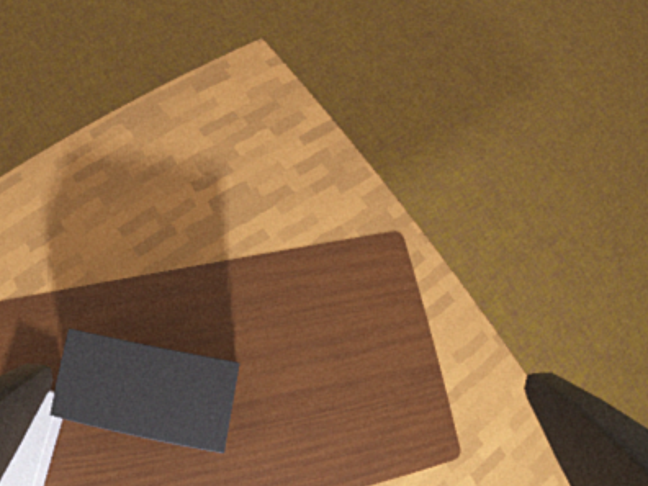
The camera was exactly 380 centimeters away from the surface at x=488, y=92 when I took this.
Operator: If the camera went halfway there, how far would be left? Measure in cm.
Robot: 190
